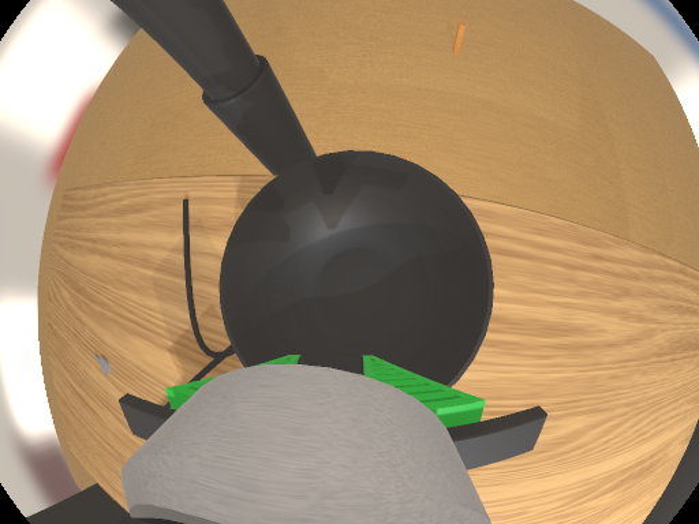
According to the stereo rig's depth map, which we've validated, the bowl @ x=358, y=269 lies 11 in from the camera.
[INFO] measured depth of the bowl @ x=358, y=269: 11 in
